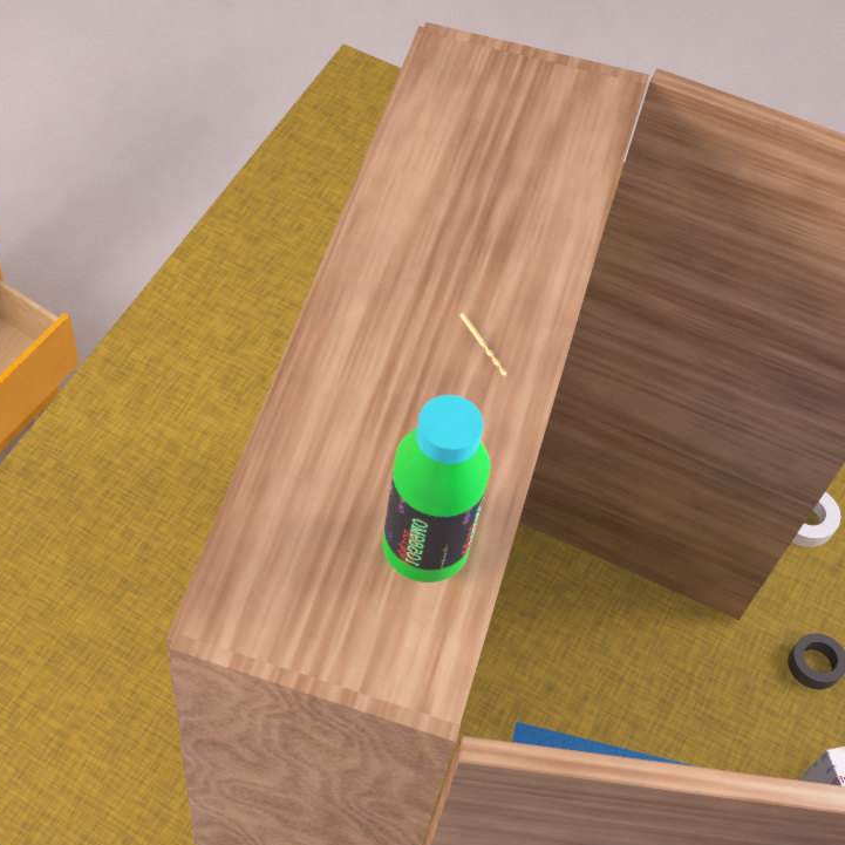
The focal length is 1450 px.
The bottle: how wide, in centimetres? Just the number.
4.5
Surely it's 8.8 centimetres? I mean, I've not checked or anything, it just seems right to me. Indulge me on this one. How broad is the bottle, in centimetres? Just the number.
4.5
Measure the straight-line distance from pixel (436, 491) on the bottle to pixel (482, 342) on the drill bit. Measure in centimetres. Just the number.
18.1
